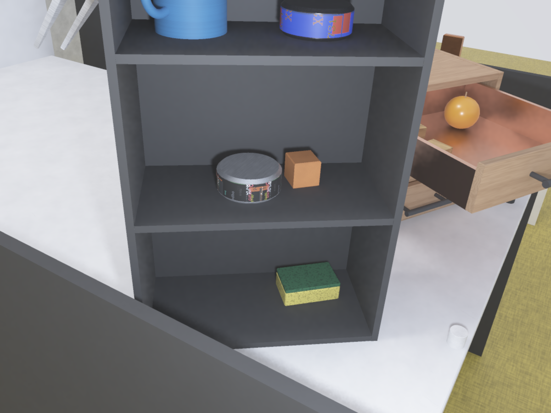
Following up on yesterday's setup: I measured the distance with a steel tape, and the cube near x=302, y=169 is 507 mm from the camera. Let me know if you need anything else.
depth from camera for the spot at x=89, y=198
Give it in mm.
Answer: 776 mm
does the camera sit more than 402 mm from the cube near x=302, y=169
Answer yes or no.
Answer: yes
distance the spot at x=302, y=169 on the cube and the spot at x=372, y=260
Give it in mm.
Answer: 122 mm
